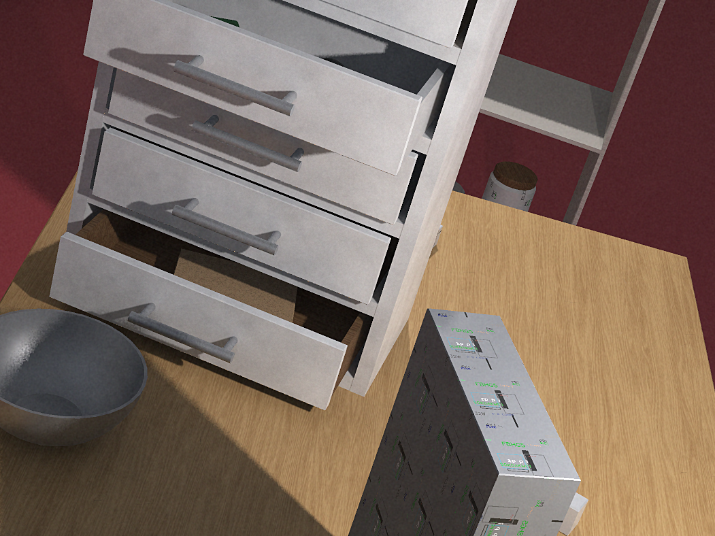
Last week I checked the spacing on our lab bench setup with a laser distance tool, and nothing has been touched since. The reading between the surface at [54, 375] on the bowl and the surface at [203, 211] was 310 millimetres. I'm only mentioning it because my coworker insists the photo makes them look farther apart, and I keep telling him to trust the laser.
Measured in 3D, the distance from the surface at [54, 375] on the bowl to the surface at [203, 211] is 310 millimetres.
